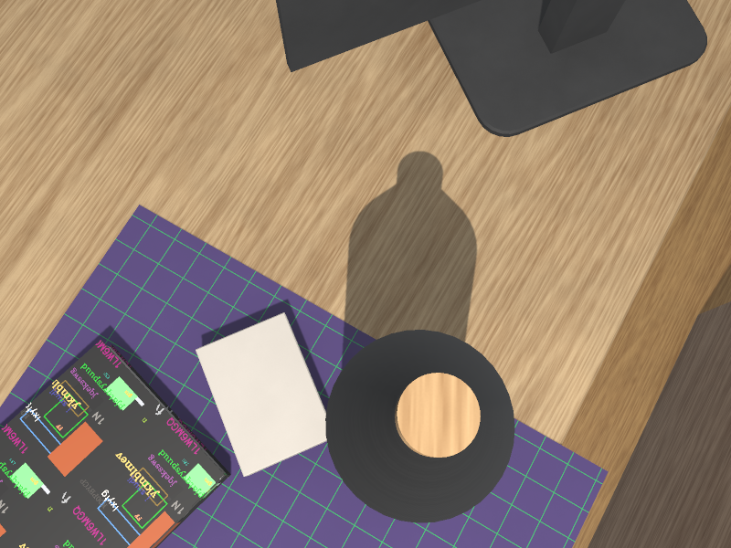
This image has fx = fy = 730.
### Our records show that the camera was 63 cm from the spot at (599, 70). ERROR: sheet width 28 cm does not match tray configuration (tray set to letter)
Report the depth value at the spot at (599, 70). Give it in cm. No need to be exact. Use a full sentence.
The distance from the camera to the spot at (599, 70) is 63 cm.

